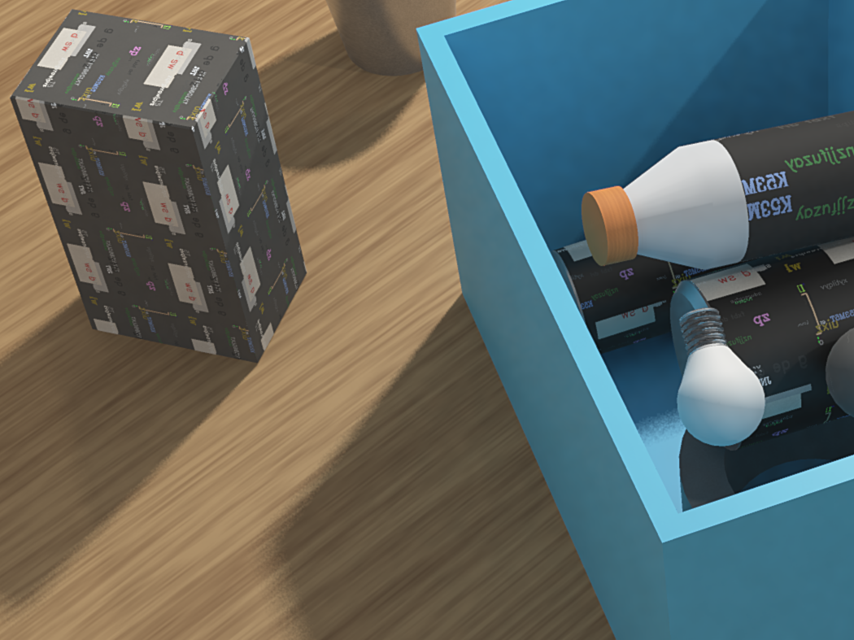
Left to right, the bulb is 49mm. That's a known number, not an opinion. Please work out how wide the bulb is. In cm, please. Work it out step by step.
Physical span ≈ 4.9 cm (from the question)
No estimate is needed, so the answer is 4.9 cm.
